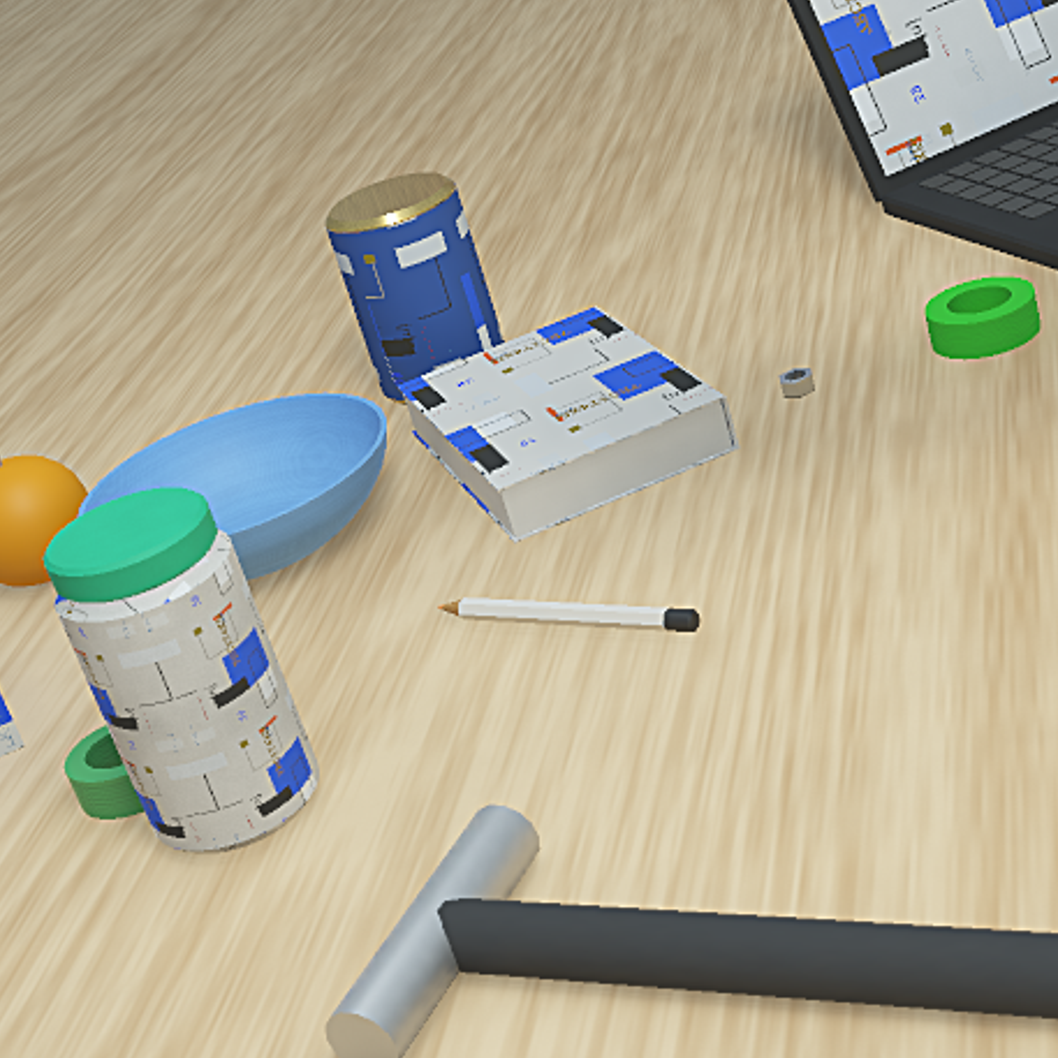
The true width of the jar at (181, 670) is 67 mm.
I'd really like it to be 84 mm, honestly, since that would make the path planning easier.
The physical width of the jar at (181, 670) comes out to 67 mm.
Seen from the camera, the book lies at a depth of 1048 mm.
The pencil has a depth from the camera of 922 mm.
